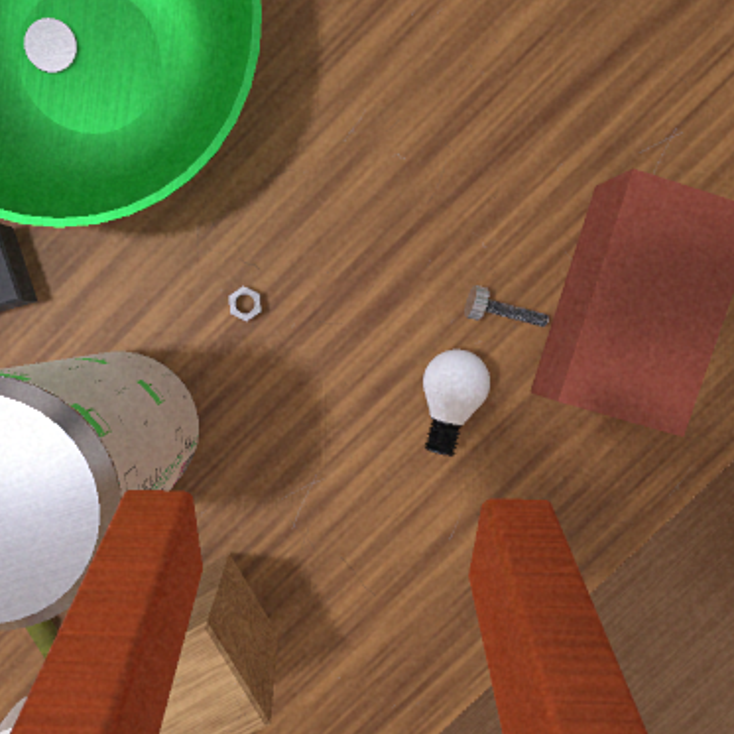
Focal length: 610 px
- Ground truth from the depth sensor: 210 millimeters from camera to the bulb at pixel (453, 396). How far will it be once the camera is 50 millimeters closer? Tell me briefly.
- That would be 160 millimeters.
